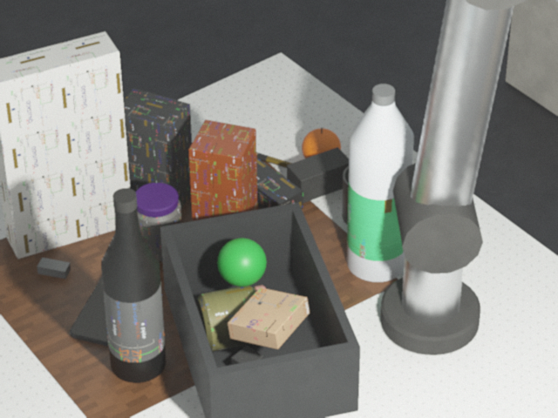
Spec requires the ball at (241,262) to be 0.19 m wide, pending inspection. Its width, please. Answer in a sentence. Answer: In reality, the ball at (241,262) is 0.06 m wide.
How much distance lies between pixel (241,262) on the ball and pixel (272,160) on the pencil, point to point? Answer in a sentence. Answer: A string stretched from pixel (241,262) on the ball to pixel (272,160) on the pencil would measure 0.38 m.
